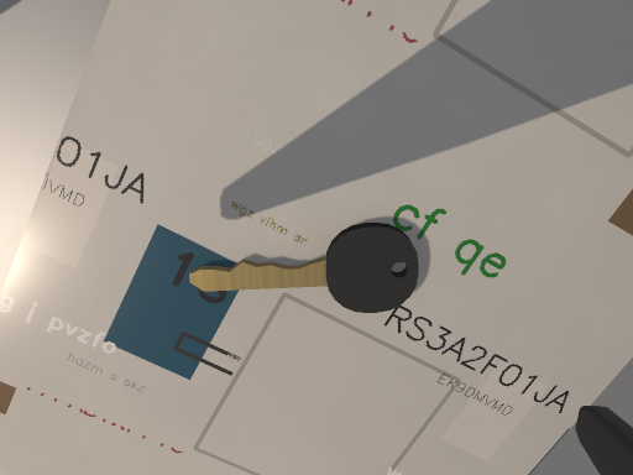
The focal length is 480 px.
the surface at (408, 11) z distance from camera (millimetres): 98
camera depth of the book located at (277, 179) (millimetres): 109
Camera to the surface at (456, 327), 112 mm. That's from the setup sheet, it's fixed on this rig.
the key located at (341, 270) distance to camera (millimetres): 104
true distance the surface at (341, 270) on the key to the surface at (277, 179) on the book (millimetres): 24
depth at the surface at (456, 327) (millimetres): 112
